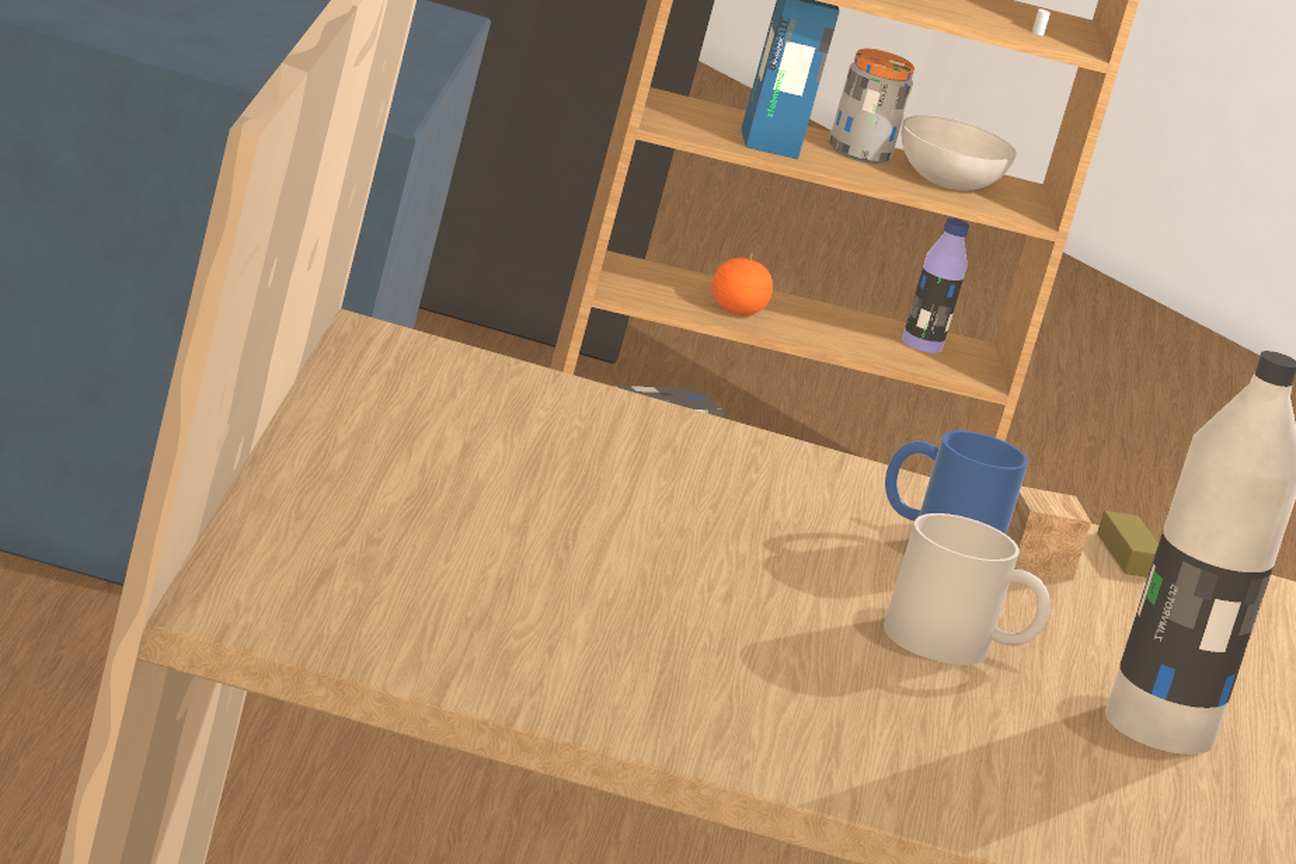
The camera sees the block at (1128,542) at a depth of 3.84 m.
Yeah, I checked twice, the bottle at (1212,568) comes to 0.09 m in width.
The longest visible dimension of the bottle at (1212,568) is 0.34 m.
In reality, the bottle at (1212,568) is 0.09 m wide.
